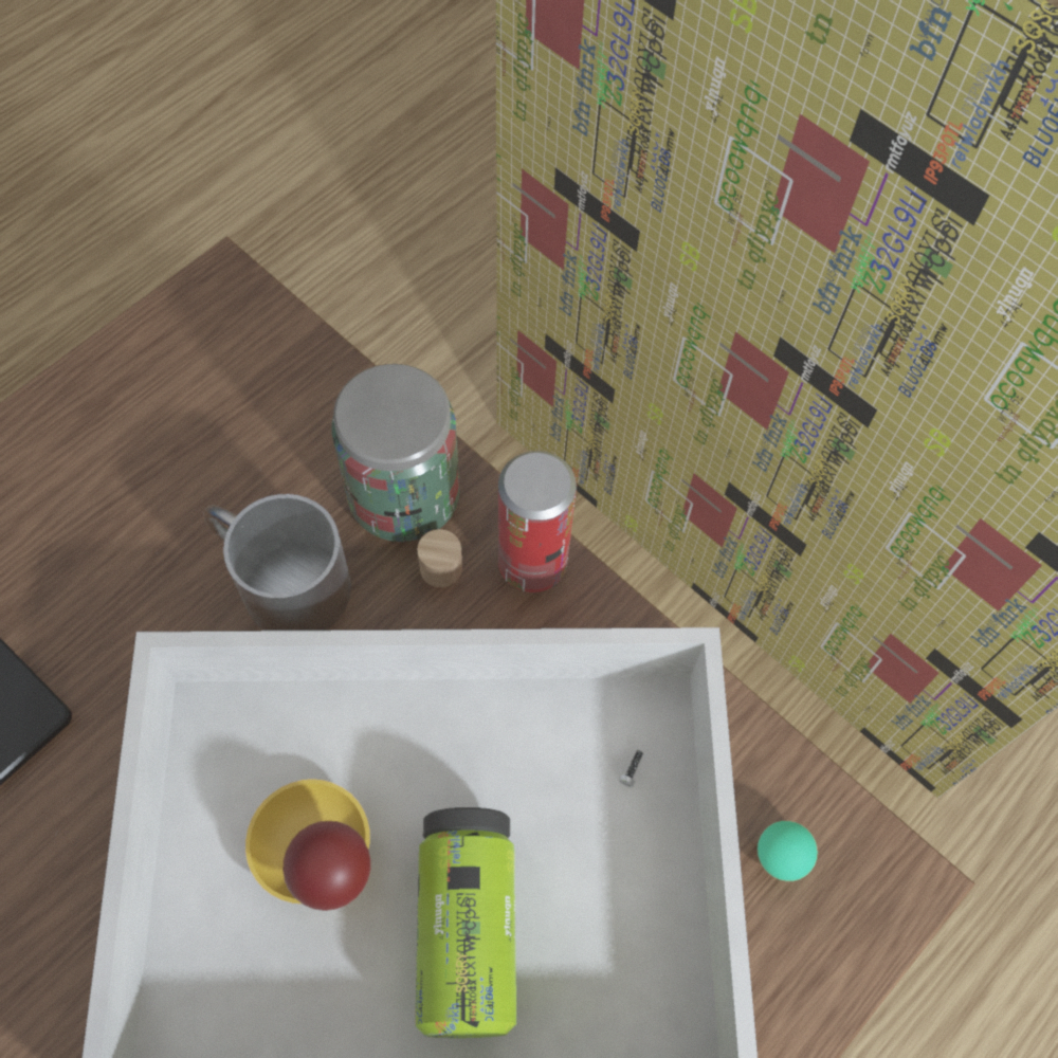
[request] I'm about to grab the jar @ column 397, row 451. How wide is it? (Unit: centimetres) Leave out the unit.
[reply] 8.4
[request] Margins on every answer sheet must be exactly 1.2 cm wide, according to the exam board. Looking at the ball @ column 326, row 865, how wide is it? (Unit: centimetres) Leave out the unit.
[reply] 5.5
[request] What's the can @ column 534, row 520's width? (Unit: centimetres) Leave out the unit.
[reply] 5.1
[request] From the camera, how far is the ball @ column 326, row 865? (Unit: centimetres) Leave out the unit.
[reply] 79
